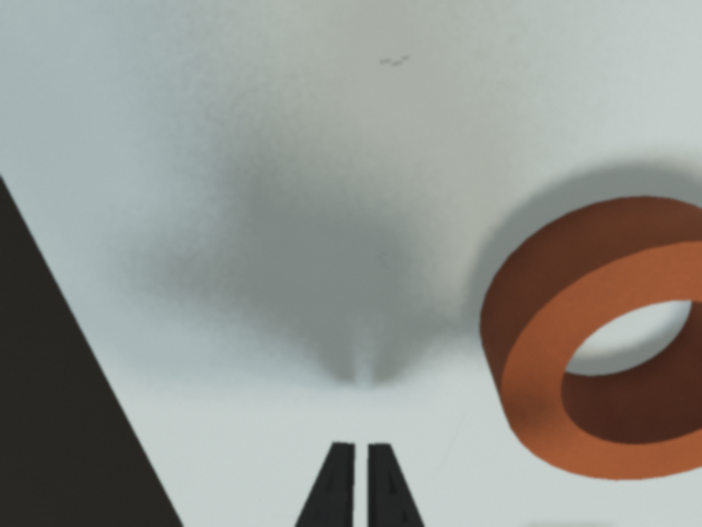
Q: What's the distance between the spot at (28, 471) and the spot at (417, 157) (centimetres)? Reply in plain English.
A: Straight line: 31.3 cm.
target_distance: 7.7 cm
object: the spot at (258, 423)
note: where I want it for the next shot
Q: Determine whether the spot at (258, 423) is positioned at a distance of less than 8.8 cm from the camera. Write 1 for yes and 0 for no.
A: 0
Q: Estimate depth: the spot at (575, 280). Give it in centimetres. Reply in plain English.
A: The depth is 7.1 cm.
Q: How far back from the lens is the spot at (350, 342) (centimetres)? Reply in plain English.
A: 10.2 cm from the camera.
